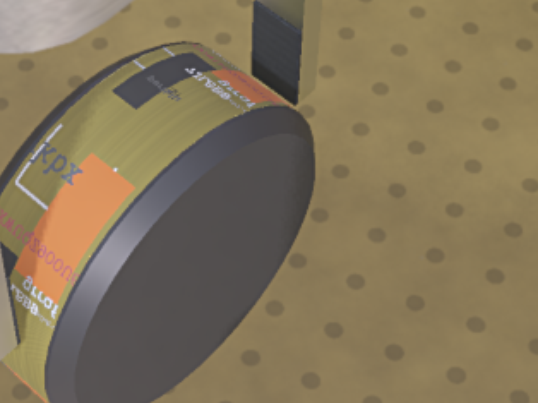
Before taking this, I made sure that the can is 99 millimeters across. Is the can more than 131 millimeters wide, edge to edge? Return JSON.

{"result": false}

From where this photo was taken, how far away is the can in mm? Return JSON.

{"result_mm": 415}

